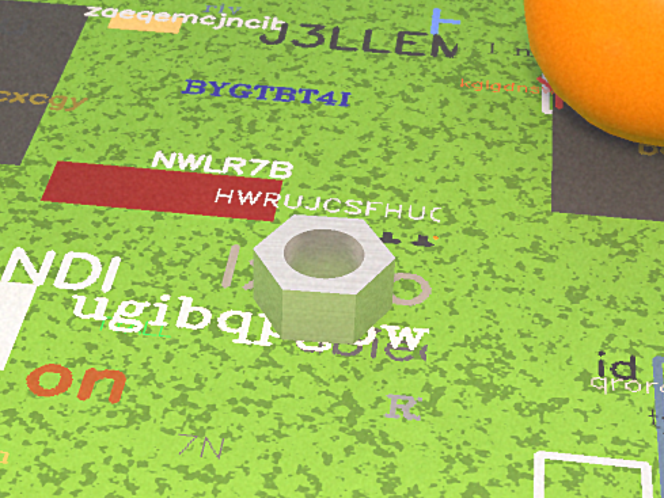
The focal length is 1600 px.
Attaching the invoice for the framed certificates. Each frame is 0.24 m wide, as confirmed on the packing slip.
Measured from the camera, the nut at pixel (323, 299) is 0.324 m away.
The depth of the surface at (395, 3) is 0.446 m.
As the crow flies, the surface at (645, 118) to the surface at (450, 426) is 0.096 m.
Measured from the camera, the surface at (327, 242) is 0.342 m away.
